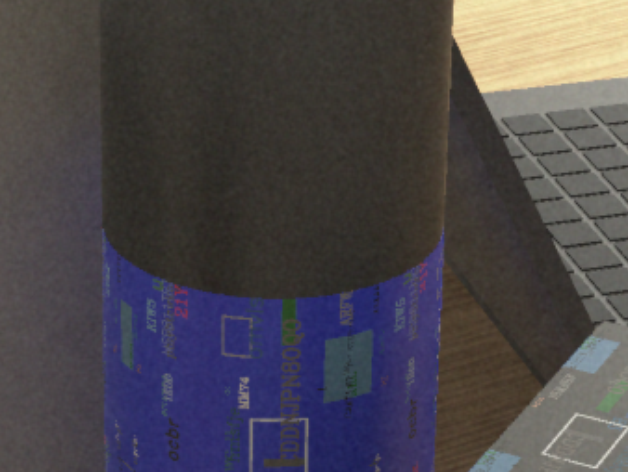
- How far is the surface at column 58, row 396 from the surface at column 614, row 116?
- Approximately 40.6 centimetres.
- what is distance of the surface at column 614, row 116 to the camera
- Approximately 116.7 centimetres.
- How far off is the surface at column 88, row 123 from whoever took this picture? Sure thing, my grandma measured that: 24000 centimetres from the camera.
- About 78.9 centimetres, going by the photo. Is 24000 centimetres a typo?
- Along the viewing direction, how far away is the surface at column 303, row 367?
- Approximately 72.9 centimetres.
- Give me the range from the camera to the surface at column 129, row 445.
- Approximately 76 centimetres.
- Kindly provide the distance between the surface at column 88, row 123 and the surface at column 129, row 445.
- Approximately 8.9 centimetres.
